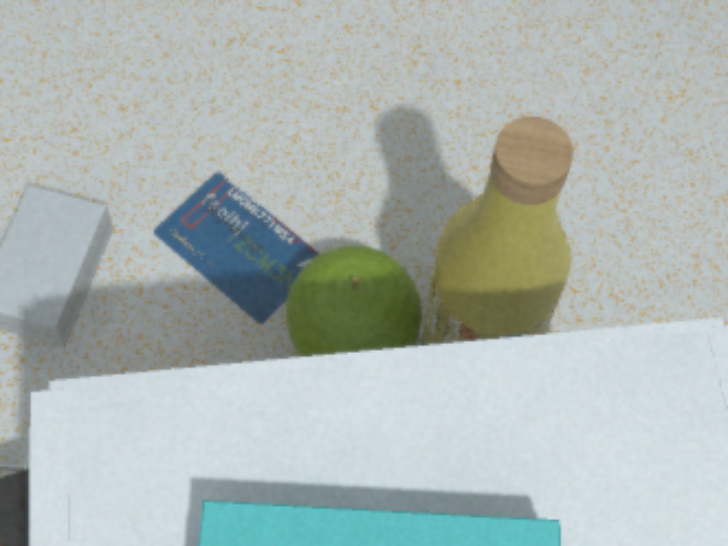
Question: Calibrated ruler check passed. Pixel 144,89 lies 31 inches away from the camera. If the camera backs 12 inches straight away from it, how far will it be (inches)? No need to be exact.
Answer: It works out to 43 inches.

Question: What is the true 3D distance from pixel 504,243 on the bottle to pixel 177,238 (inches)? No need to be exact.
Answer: As the crow flies, pixel 504,243 on the bottle to pixel 177,238 is 10 inches.

